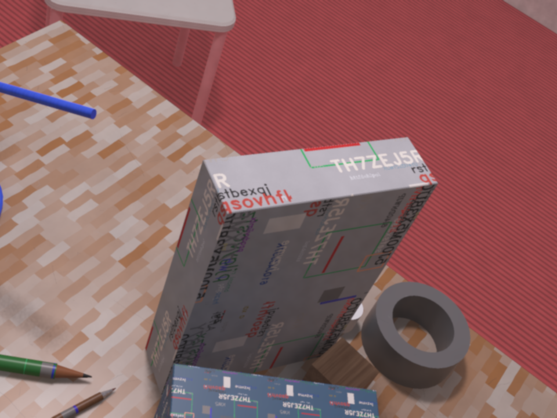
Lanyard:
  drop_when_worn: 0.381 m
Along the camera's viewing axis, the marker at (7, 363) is 0.788 m out.
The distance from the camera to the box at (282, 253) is 0.697 m.
